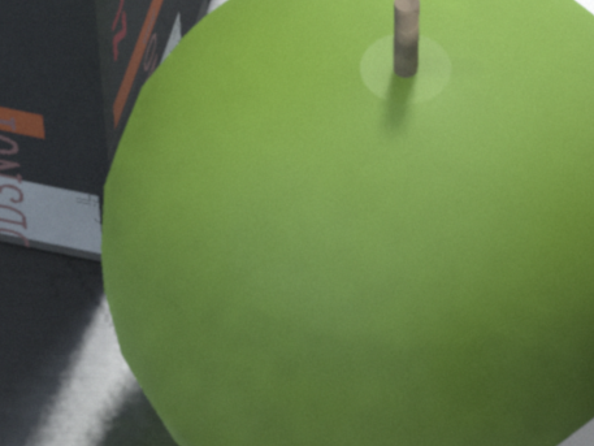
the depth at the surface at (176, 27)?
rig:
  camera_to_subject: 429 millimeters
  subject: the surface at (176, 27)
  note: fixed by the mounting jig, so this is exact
429 millimeters
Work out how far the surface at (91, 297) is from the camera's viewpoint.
421 millimeters
